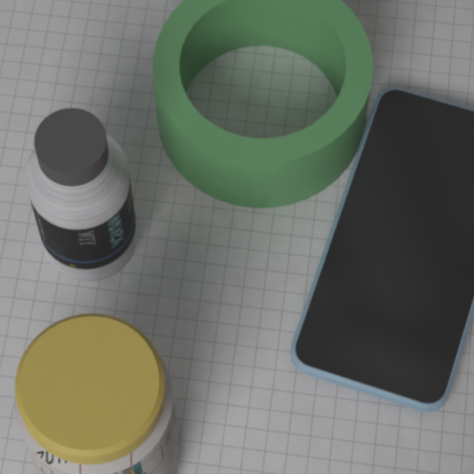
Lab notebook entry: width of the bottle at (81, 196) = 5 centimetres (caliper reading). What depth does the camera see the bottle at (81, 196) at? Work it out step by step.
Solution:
True size: about 5.0 cm (from the question)
Opposite edges: (31, 206), (130, 182)
Size in pixels = sqrt((130 - 31)^2 + (206 - 182)^2) = 102 px
Focal length: about 1590 px
Distance from the camera = focal length * true size / size in pixels = 1590 * 5.0 / 102 = 77.9 cm
